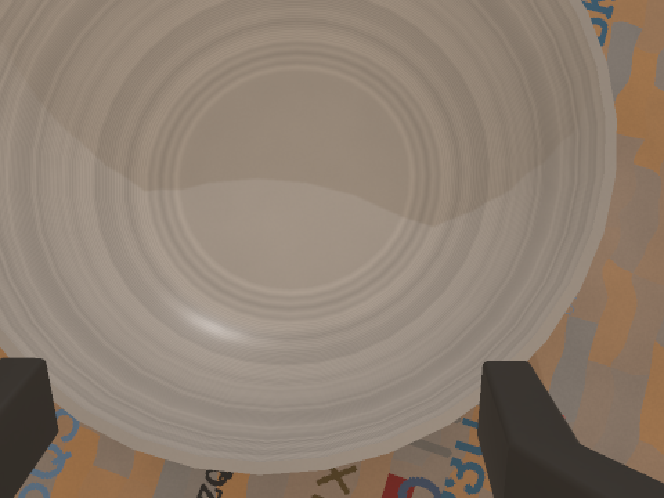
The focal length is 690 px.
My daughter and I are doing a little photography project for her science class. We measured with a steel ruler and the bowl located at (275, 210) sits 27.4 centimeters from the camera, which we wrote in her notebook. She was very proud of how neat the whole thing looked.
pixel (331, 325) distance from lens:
25.8 centimeters
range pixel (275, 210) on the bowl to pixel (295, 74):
5.9 centimeters
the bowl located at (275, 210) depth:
27.4 centimeters
